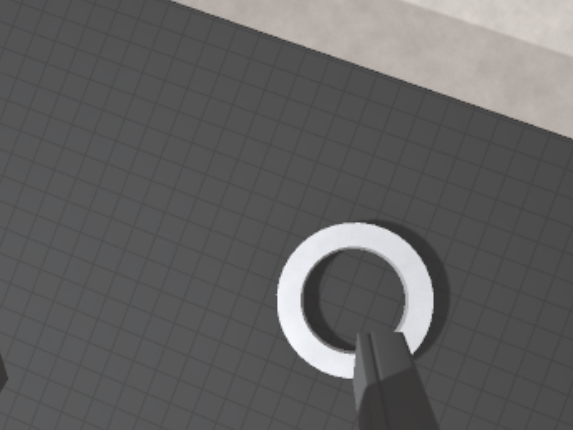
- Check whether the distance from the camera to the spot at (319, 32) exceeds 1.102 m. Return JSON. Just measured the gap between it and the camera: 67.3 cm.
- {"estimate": false}
